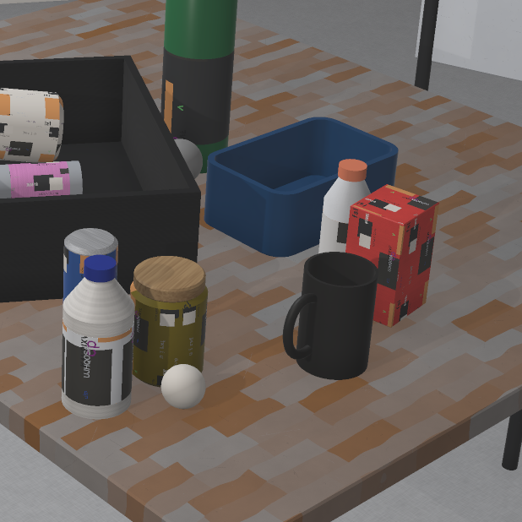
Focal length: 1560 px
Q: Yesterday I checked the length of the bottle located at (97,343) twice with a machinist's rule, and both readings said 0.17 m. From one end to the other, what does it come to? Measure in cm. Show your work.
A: Physical size = 17.0 cm (from the question)
There's nothing to calculate: the length is 17.0 cm.
